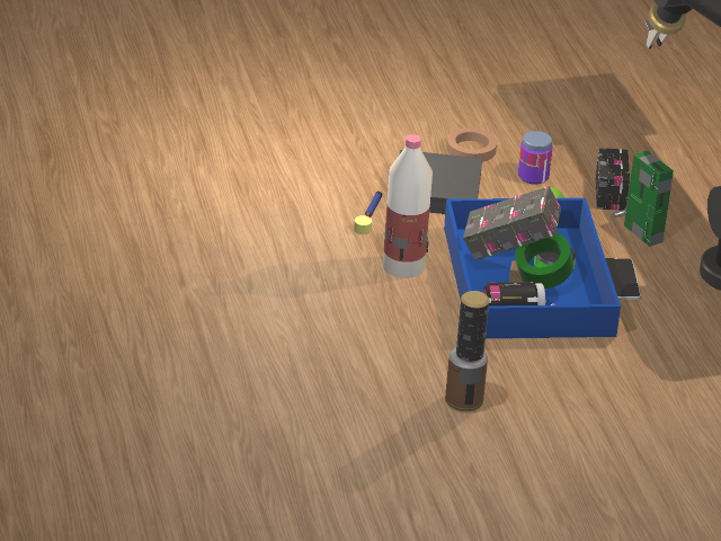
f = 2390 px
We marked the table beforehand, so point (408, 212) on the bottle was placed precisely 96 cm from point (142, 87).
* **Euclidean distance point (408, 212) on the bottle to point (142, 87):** 96 cm
